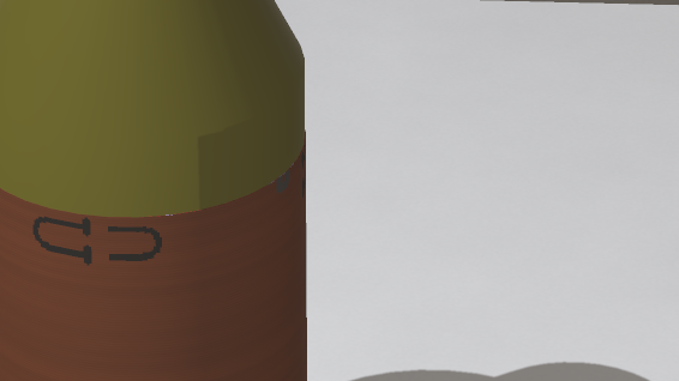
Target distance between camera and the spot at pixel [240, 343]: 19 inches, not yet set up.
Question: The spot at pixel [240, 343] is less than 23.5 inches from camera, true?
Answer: Yes

